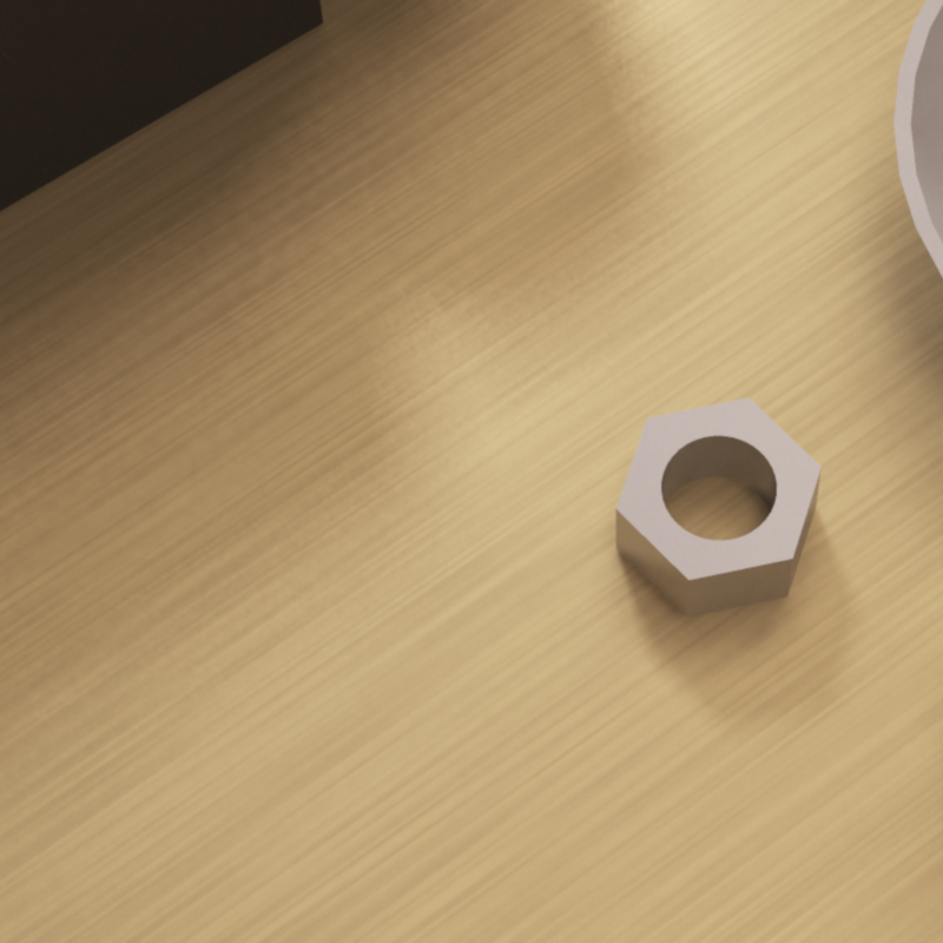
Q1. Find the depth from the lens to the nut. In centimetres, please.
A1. 60.4

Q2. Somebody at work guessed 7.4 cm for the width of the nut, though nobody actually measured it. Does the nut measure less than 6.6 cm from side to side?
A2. yes

